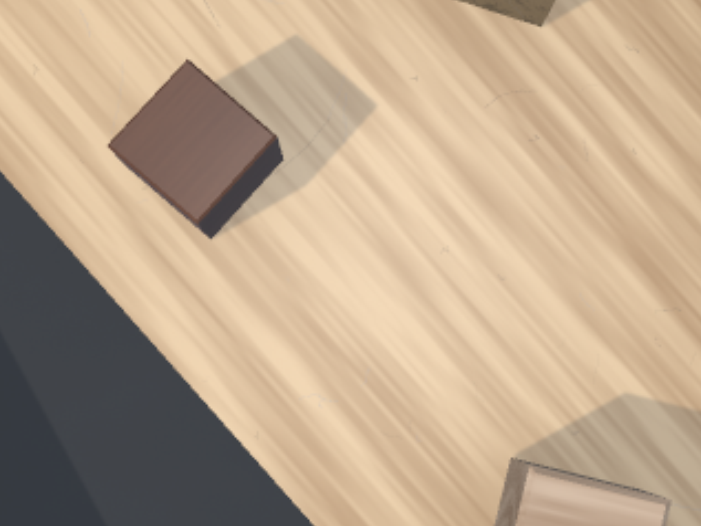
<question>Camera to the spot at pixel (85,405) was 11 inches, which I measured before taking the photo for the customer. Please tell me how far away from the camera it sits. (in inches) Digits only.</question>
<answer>11</answer>
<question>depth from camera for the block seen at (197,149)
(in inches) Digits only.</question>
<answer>10.2</answer>
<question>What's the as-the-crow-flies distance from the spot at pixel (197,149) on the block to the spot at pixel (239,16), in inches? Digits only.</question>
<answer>1.9</answer>
